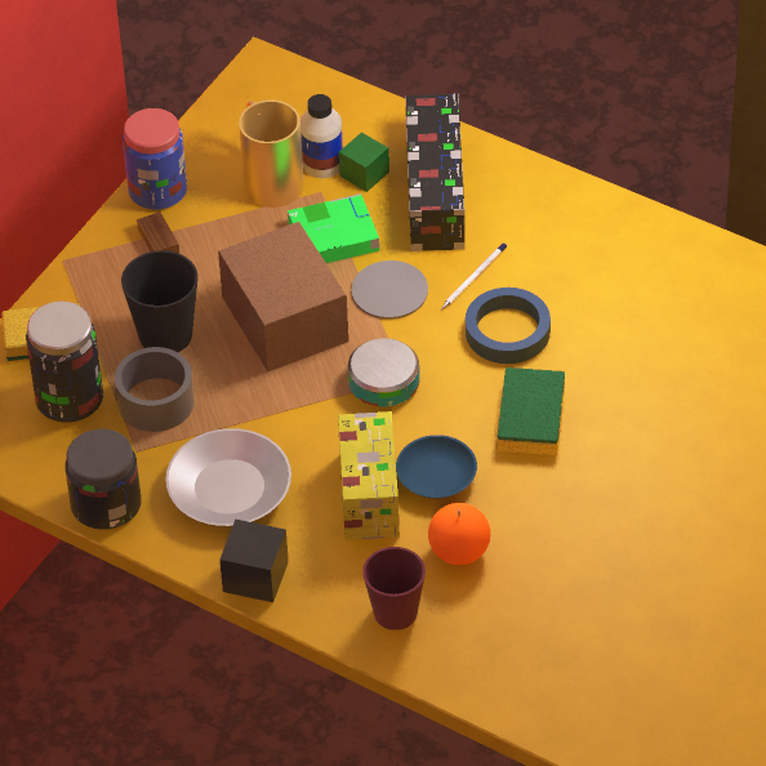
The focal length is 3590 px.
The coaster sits 4.37 meters from the camera.
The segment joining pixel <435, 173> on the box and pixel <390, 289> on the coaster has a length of 0.16 meters.
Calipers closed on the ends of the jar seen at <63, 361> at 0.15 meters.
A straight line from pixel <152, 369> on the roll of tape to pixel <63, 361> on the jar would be 0.15 meters long.
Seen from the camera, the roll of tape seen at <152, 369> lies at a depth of 4.36 meters.
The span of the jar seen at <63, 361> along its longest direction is 0.15 meters.
